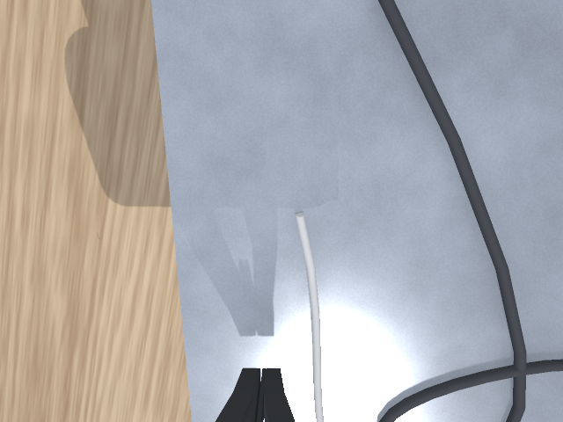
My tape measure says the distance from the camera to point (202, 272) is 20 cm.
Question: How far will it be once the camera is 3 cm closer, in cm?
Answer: 17

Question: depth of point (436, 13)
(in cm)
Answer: 18

